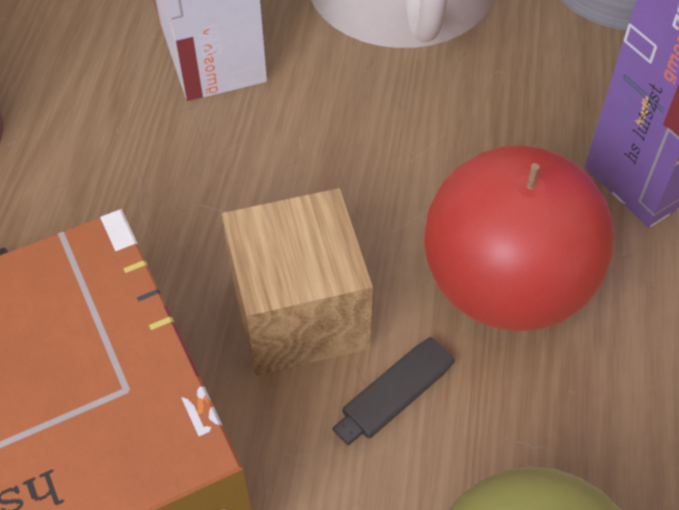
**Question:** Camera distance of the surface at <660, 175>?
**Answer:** Roughly 14.5 inches.

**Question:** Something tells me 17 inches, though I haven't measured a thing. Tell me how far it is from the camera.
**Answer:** Roughly 14.5 inches.

